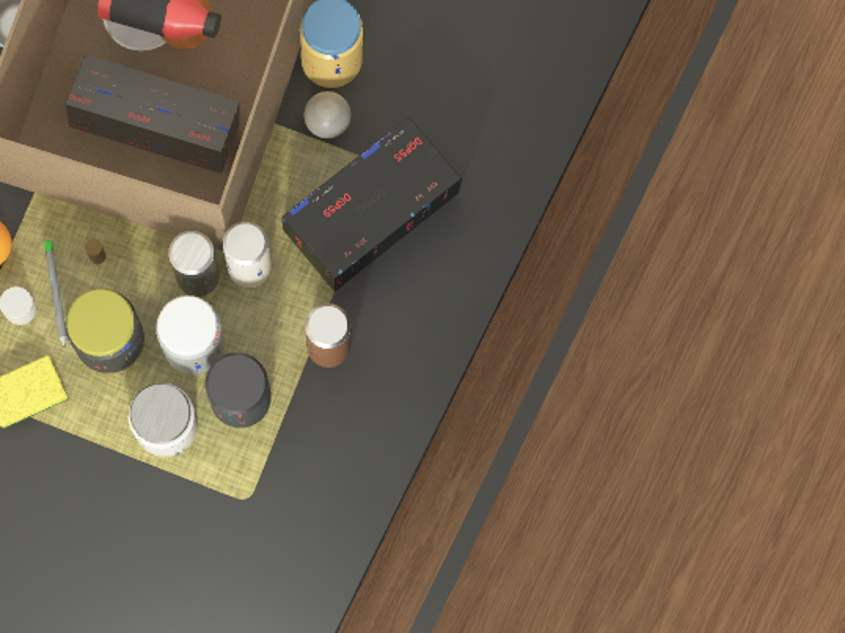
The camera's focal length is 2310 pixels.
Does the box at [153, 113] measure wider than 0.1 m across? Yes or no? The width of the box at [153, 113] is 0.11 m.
yes
